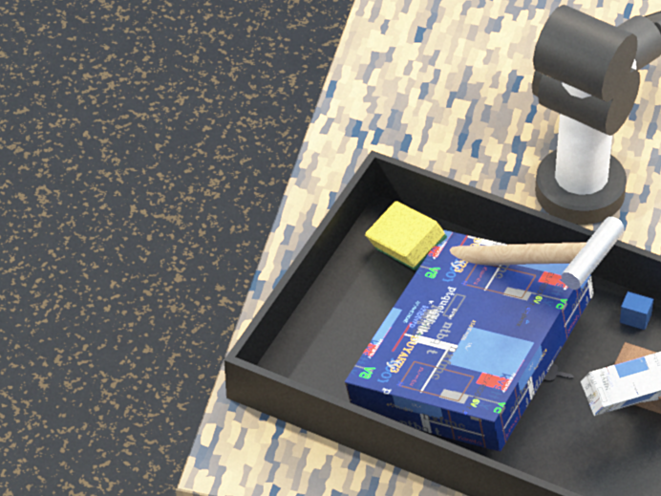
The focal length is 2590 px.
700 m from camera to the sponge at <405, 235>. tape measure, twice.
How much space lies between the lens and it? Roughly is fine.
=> 700 m can't be right. It looks like about 3.3 m.
